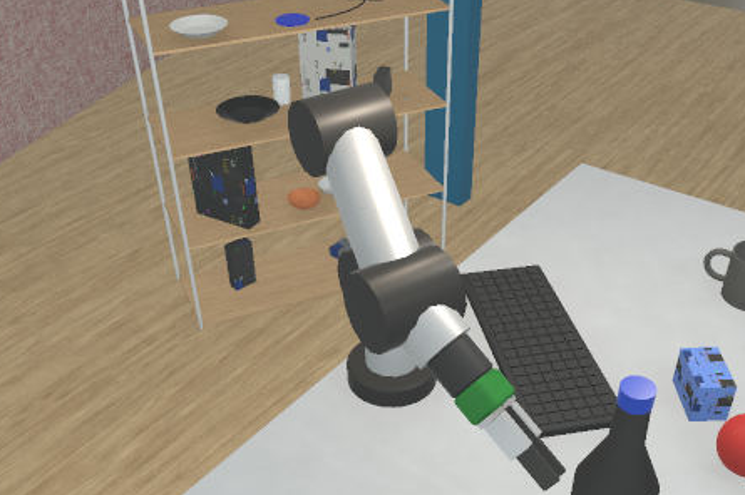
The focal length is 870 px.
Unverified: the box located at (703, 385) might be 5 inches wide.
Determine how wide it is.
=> Approximately 3.1 inches.
